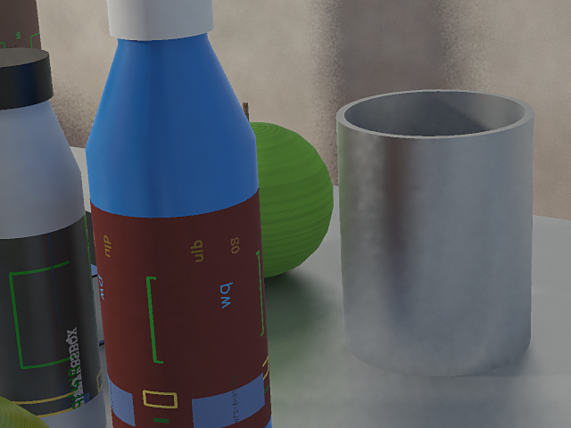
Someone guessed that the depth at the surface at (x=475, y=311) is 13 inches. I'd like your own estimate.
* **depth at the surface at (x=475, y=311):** 18 inches.
